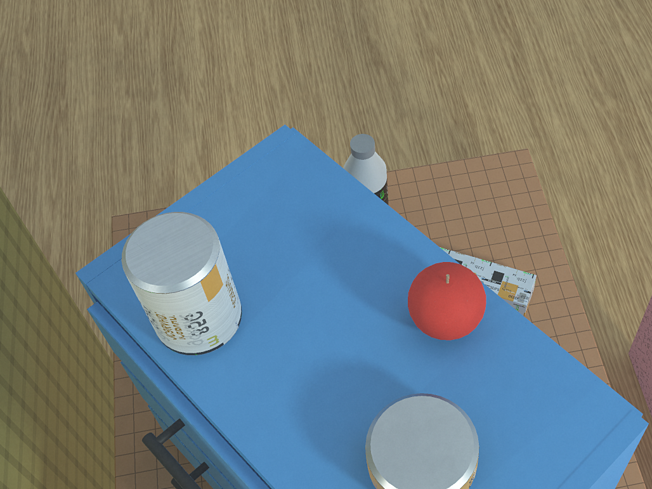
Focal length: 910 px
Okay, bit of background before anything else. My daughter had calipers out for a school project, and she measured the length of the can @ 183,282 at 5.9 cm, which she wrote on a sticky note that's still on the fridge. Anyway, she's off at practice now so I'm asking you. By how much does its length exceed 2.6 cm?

It works out to 3.3 cm.

